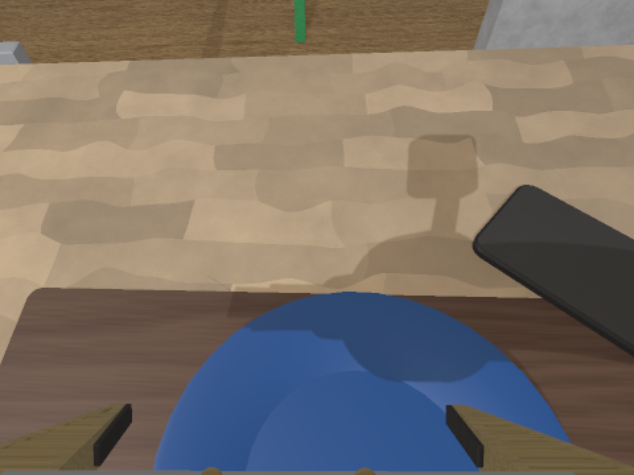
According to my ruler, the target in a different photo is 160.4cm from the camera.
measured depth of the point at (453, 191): 33.4cm
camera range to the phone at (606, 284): 28.3cm
